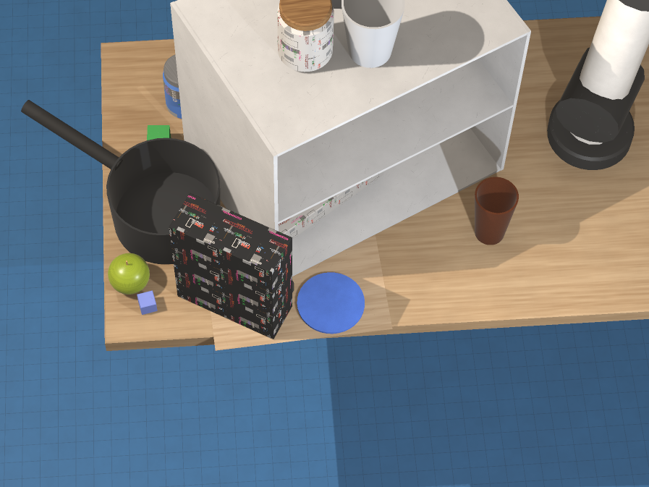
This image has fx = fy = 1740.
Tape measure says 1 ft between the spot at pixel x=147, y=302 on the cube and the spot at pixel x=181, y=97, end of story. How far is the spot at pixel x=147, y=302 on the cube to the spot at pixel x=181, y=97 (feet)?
1 ft

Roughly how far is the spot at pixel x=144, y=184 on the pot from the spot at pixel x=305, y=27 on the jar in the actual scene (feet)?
1.7 ft

